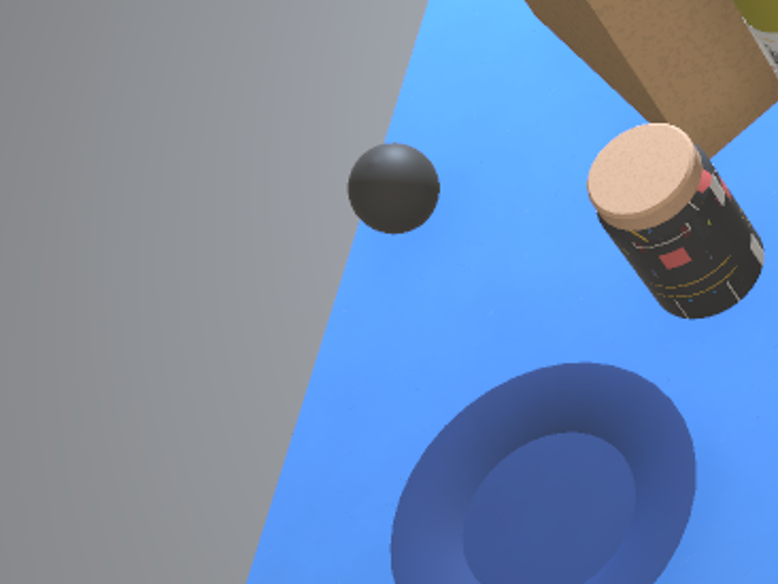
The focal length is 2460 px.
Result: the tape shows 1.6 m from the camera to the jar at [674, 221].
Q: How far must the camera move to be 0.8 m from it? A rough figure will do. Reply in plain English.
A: That would be 0.8 m.
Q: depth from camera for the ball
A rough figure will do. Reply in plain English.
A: The camera sees the ball at a depth of 1.8 m.
